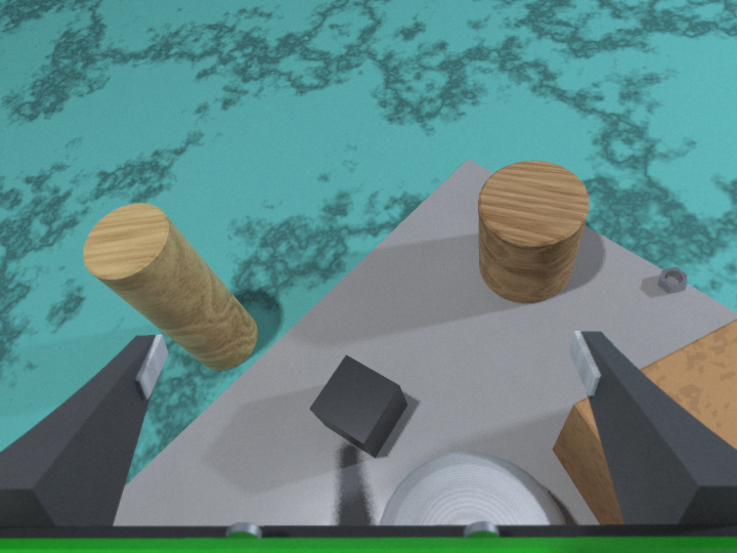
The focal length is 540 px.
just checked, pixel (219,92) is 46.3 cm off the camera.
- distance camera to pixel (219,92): 46.3 cm.
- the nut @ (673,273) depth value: 30.5 cm.
